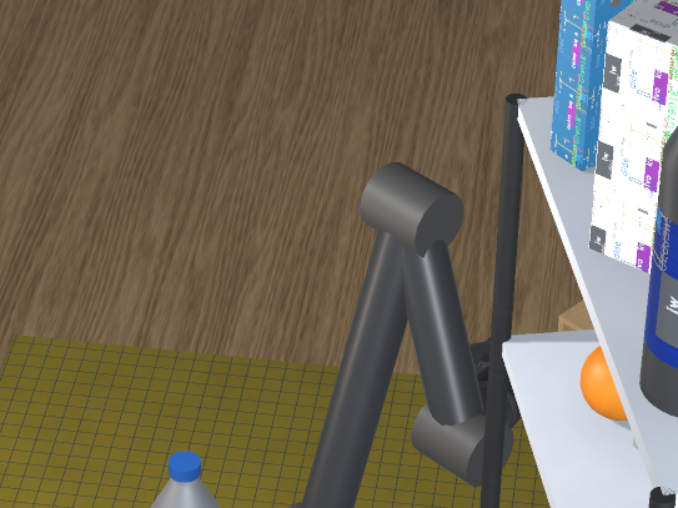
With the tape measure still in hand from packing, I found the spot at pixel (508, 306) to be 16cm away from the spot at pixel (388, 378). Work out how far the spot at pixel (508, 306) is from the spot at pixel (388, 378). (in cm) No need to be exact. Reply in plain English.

The answer is 16cm.

